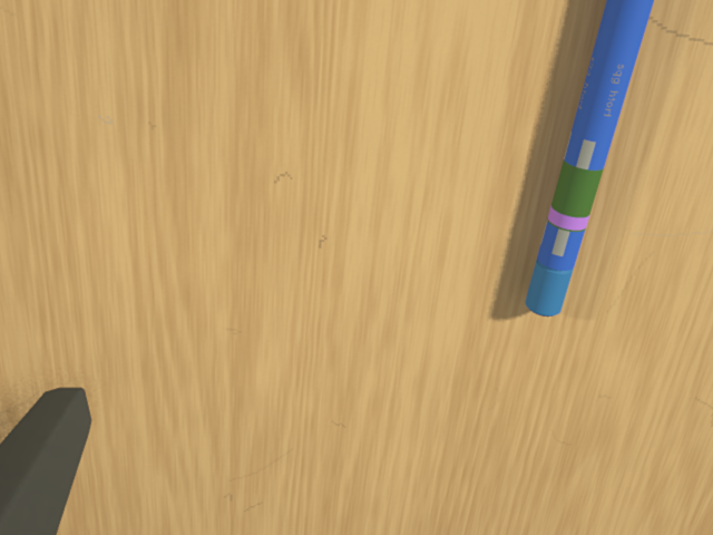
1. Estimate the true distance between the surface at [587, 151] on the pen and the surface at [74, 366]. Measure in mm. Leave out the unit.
152
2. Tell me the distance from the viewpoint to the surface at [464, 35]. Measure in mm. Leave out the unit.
178
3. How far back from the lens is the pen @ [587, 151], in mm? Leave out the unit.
183
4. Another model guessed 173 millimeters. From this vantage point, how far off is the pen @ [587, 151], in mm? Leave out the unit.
183
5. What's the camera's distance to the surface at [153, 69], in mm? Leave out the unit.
179
